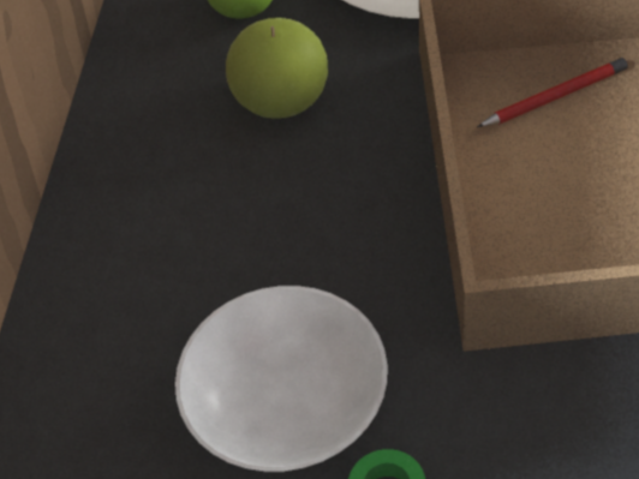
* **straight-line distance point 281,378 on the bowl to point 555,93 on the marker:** 33.6 centimeters
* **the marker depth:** 127 centimeters
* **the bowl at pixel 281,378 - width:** 14.5 centimeters
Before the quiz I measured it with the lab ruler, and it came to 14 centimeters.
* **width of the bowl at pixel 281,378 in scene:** 14 centimeters
